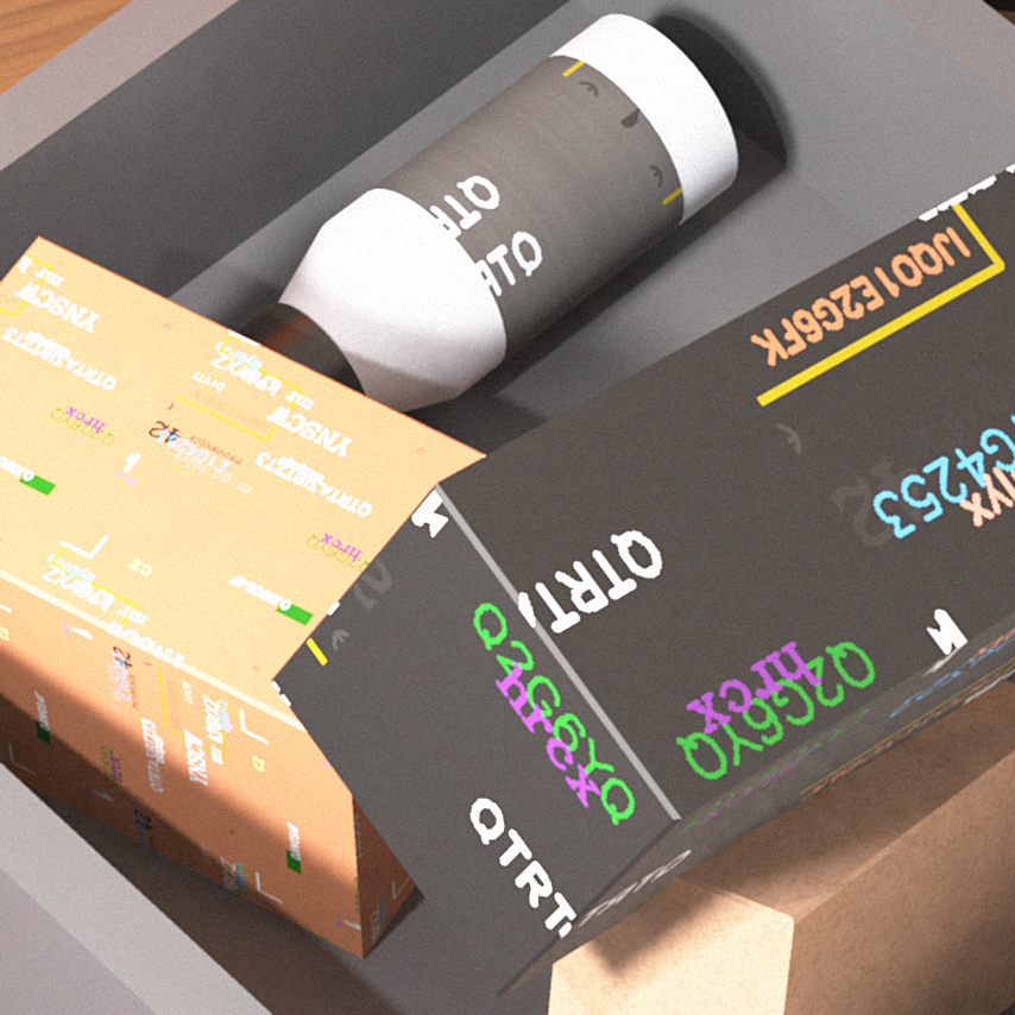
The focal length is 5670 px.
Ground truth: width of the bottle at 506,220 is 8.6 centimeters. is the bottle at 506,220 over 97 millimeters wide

No.

